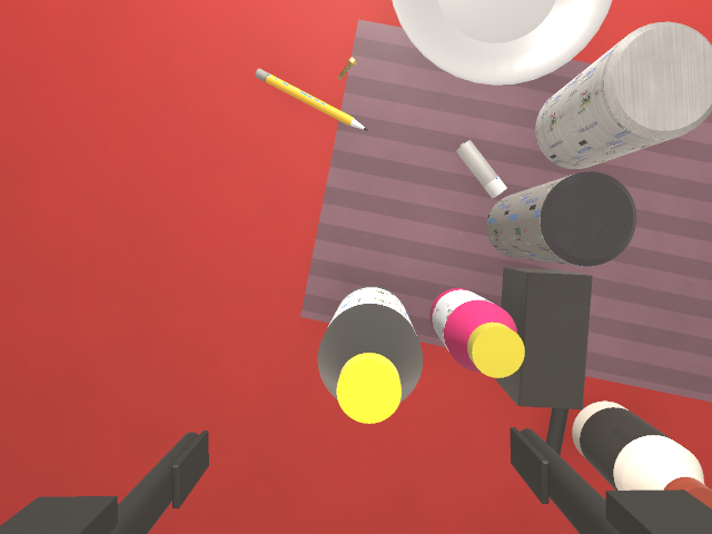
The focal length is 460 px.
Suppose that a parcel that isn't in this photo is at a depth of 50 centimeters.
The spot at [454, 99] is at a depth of 39 centimeters.
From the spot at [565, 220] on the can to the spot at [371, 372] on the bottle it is 14 centimeters.
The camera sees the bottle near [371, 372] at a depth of 21 centimeters.
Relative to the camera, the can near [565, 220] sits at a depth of 26 centimeters.
